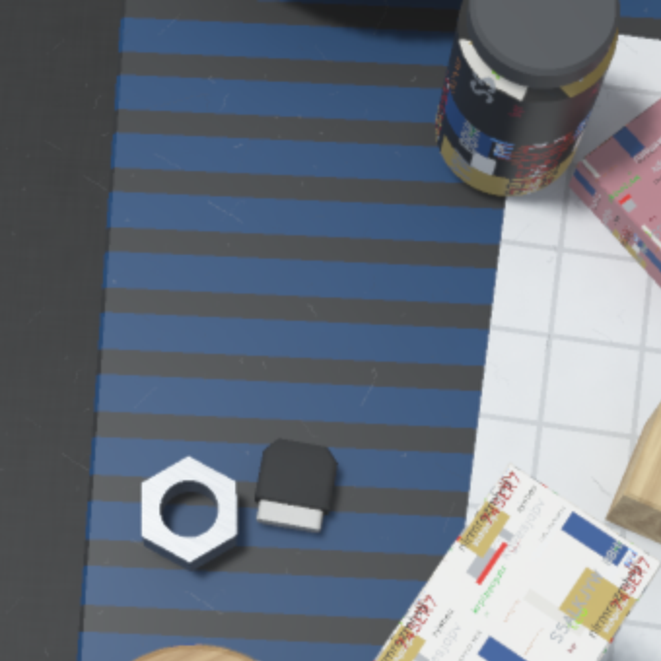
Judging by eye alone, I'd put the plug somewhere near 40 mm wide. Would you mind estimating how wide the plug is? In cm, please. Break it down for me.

Depth ≈ 84.1 cm
Endpoints: (259, 478), (330, 491)
Size in pixels = √((330 - 259)² + (491 - 478)²) = 72 px
Focal length ≈ 2030 px
Real size = depth · size in pixels / focal length = 84.1 · 72 / 2030 = 3.0 cm
